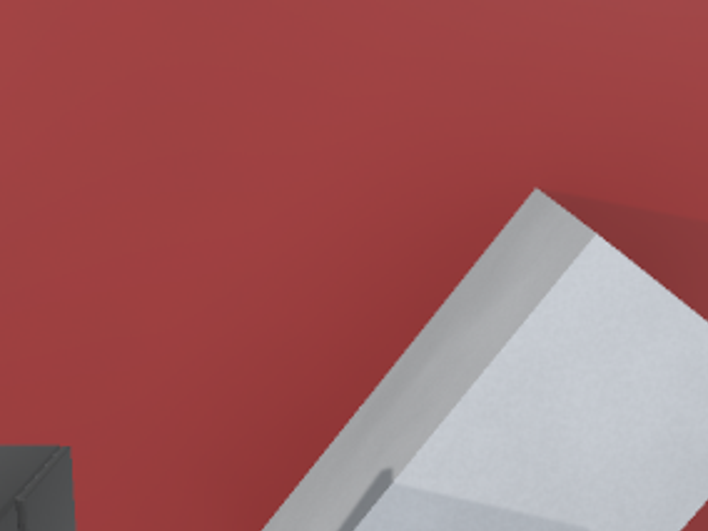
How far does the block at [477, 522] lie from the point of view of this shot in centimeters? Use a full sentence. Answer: The camera sees the block at [477, 522] at a depth of 17 centimetres.
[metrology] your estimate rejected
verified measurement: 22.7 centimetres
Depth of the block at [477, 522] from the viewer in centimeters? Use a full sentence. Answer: The camera depth at the block at [477, 522] is 22.7 centimetres.
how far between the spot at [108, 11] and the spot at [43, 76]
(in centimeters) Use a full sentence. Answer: The spot at [108, 11] and the spot at [43, 76] are 2.4 centimetres apart.
